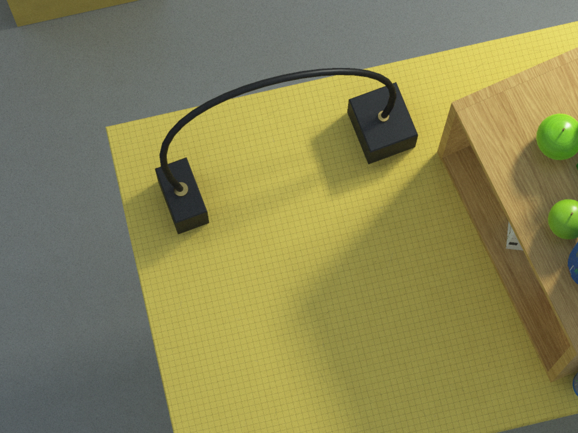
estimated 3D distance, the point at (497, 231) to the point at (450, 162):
0.14 m
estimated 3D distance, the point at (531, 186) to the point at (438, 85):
0.39 m
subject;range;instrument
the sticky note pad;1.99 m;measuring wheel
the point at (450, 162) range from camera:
3.1 m
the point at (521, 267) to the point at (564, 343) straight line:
0.14 m
